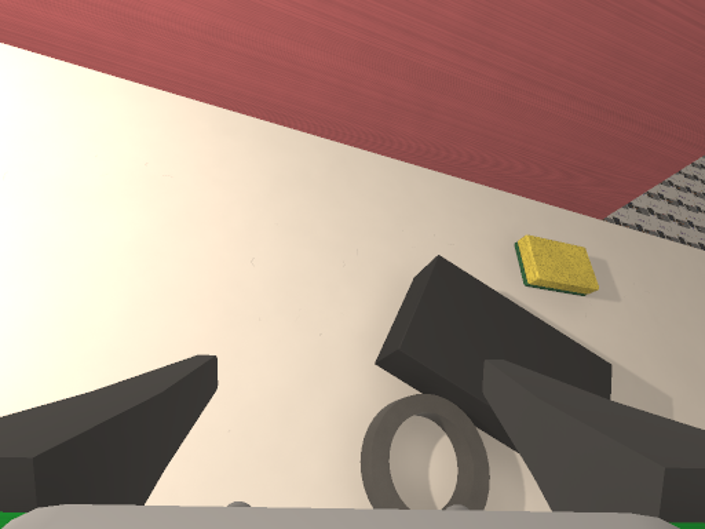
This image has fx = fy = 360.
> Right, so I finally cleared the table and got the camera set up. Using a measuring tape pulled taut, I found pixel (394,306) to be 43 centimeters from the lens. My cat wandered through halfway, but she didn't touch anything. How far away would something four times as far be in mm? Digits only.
1720
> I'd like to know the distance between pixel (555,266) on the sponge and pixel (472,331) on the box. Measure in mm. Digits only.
222
